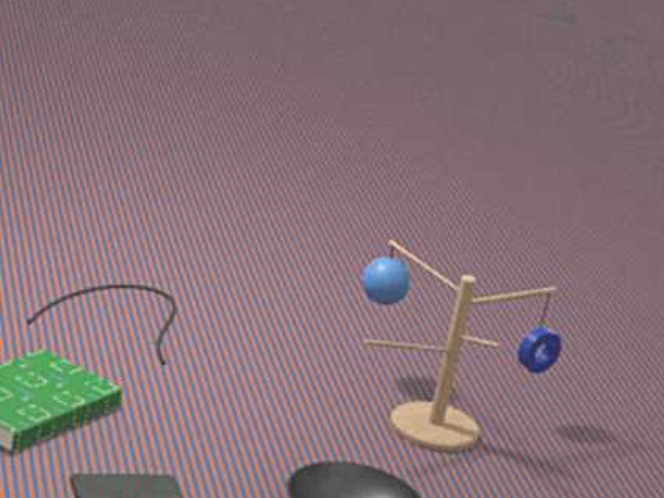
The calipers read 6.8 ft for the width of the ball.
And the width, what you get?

I think there's been a mix-up: it looks like 0.2 ft, not 6.8 ft.

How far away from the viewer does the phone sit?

8.6 ft

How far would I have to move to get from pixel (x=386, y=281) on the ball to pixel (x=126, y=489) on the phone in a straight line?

1.9 ft

